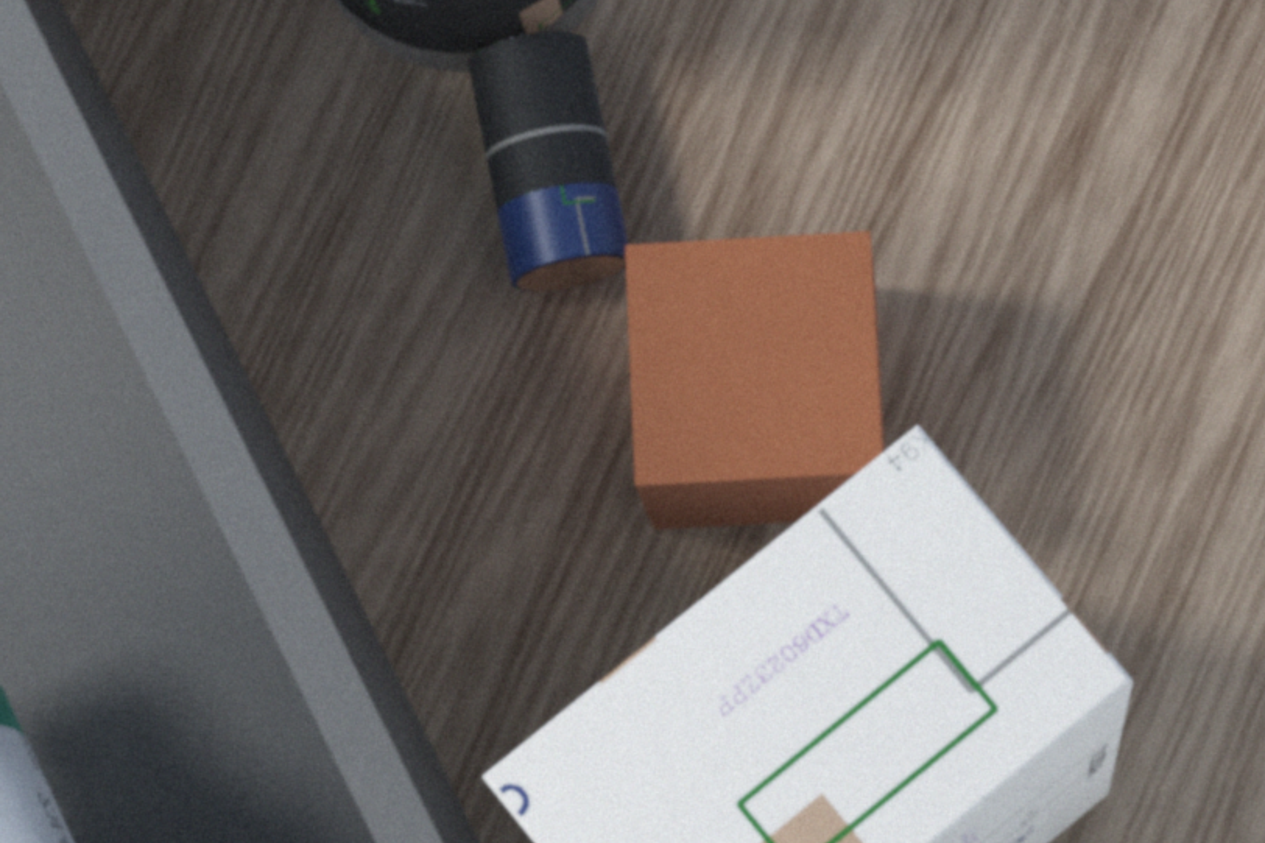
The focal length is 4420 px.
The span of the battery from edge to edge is 26 mm.
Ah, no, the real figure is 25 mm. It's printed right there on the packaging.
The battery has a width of 25 mm.
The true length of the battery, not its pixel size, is 53 mm.
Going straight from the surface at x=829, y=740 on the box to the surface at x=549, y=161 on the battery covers 202 mm.
